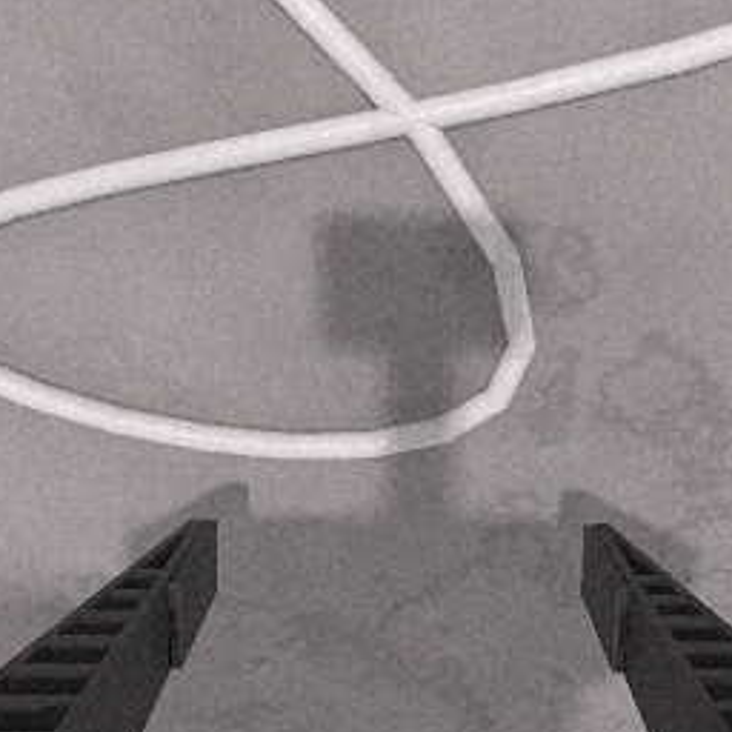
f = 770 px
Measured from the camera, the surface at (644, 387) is 173 millimetres away.
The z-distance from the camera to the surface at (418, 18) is 140 millimetres.
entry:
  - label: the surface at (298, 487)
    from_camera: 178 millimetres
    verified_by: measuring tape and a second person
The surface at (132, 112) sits 141 millimetres from the camera.
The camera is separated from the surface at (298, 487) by 178 millimetres.
